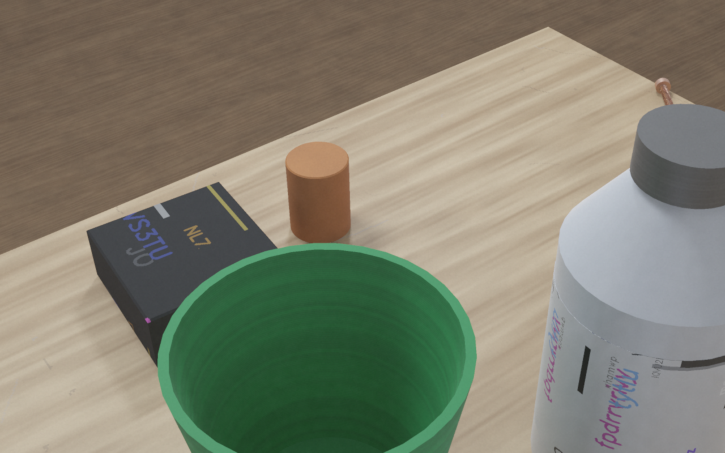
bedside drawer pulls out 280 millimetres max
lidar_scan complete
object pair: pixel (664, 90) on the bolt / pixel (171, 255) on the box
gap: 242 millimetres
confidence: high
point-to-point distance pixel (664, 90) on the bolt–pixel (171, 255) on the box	242 millimetres
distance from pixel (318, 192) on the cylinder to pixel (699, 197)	167 millimetres
